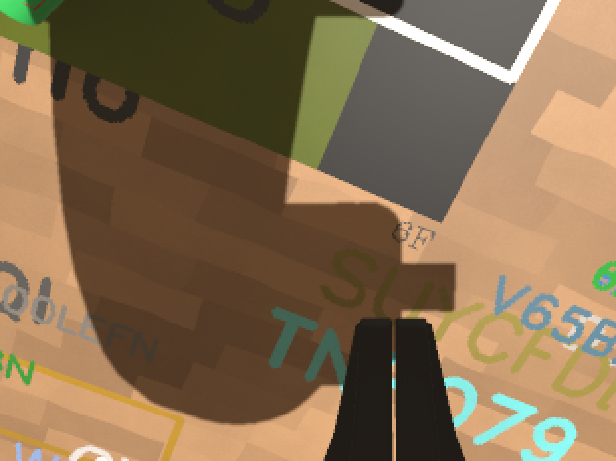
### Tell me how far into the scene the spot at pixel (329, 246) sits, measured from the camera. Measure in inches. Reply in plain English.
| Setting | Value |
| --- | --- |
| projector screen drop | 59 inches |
Looks like 8 inches.

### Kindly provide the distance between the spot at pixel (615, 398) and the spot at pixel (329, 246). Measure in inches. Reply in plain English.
Estimated: 4.7 inches.

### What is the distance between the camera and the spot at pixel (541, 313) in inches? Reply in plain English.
The camera is 7.9 inches from the spot at pixel (541, 313).

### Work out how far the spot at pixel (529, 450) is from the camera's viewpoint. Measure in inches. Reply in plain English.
Approximately 8.9 inches.

